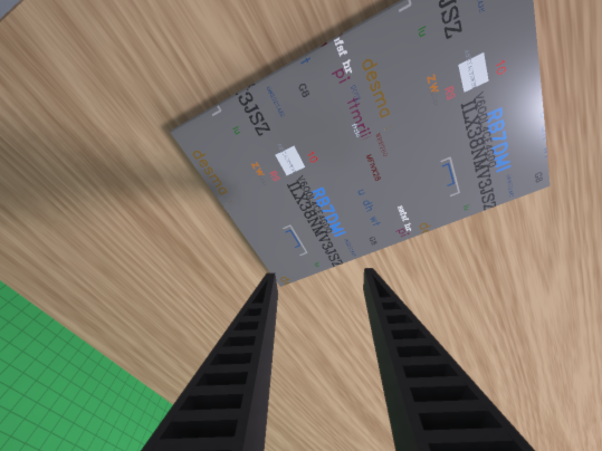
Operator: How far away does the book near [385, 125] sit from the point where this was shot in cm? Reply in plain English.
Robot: 16.8 centimetres from the camera.
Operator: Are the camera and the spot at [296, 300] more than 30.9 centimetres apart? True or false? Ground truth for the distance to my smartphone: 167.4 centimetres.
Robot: False.
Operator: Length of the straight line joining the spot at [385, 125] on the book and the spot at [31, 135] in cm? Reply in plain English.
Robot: They're about 22.1 centimetres apart.
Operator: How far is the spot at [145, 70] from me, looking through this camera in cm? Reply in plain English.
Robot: Approximately 16.6 centimetres.
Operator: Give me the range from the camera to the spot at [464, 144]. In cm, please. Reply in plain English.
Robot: It's about 17.2 centimetres away.
